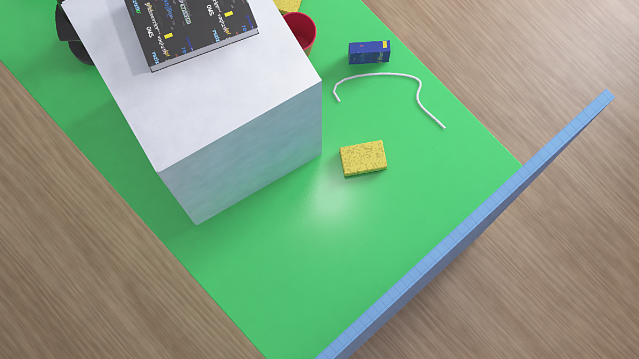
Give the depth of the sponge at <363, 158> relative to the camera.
About 2.22 metres
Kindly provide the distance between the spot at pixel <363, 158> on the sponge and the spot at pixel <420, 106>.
About 0.18 metres
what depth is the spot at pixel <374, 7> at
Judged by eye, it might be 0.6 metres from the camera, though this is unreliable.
About 3.2 metres
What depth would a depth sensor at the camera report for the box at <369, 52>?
About 2.22 metres
